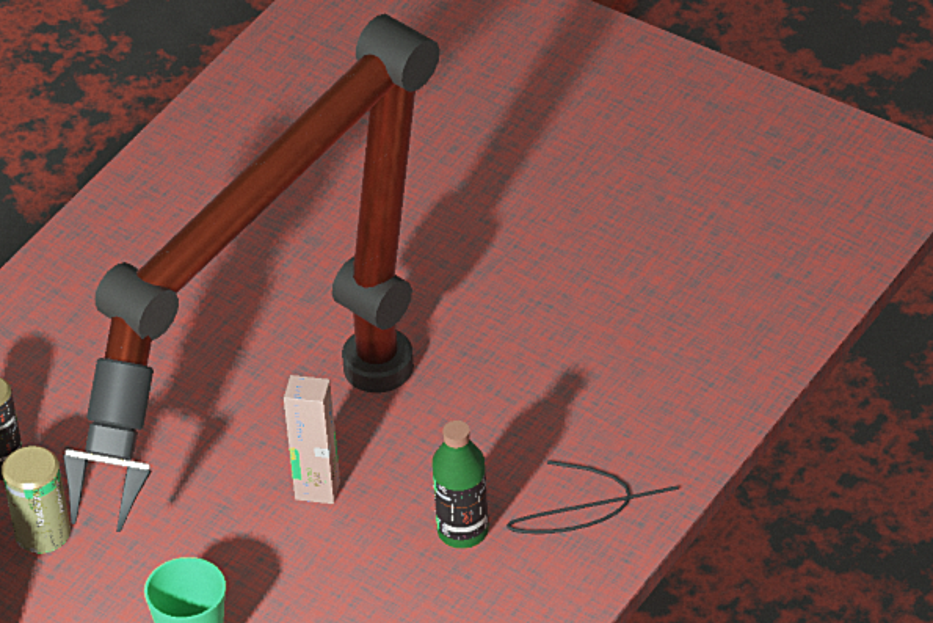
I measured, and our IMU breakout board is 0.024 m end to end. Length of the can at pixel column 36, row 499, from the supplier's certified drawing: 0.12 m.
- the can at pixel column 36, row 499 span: 0.12 m
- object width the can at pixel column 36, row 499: 0.06 m
